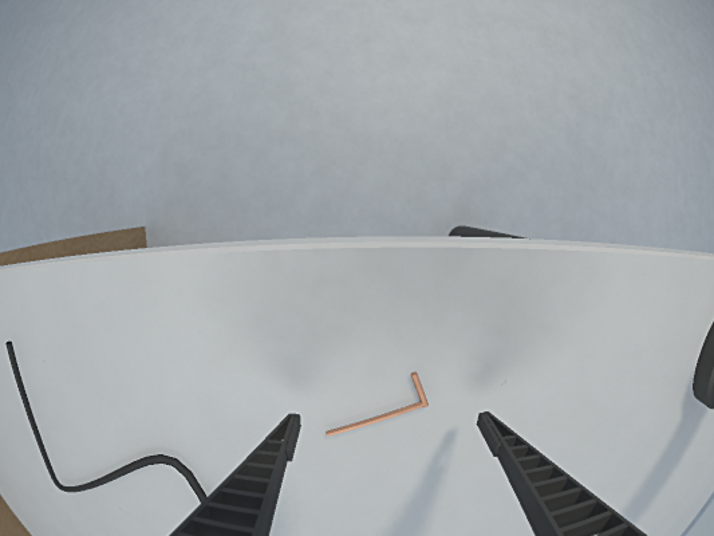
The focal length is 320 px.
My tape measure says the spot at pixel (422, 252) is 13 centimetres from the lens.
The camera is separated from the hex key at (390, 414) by 14 centimetres.
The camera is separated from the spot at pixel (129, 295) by 13 centimetres.
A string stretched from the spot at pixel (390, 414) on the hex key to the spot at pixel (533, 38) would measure 124 centimetres.
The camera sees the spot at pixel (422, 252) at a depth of 13 centimetres.
